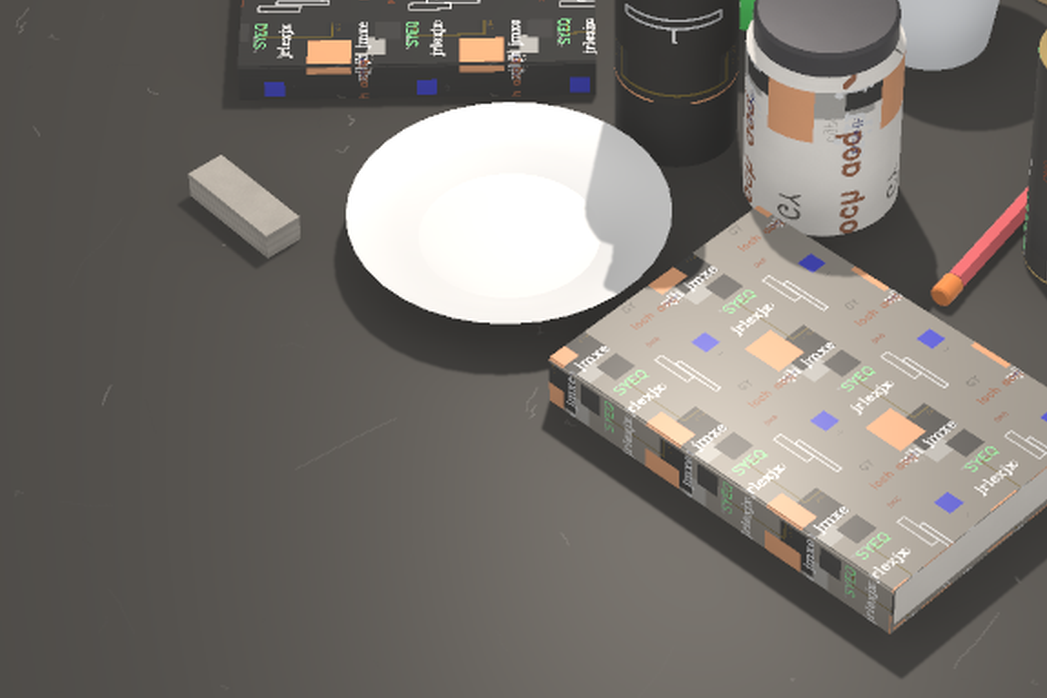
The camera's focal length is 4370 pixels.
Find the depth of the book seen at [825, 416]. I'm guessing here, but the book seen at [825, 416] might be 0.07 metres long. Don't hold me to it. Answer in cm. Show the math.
Physical size ≈ 20.9 cm
Endpoints: (646, 288), (1008, 536)
Size in pixels = √((1008 − 646)² + (536 − 288)²) = 439 px
Distance from the camera = focal length × physical size / size in pixels = 4370 × 20.9 / 439 = 208.0 cm
